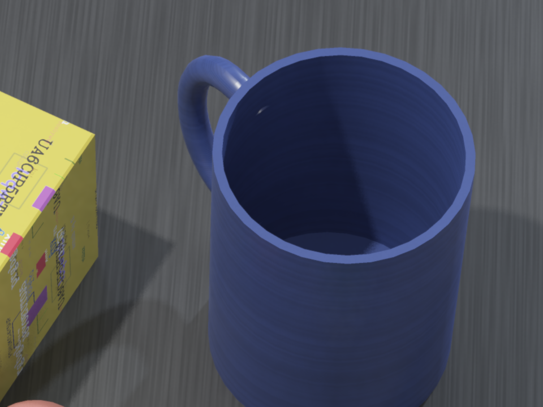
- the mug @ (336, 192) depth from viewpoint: 1144 mm.
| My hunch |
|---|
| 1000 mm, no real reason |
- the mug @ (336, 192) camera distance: 1144 mm.
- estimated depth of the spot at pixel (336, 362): 1084 mm.
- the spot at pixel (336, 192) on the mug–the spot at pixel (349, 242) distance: 26 mm.
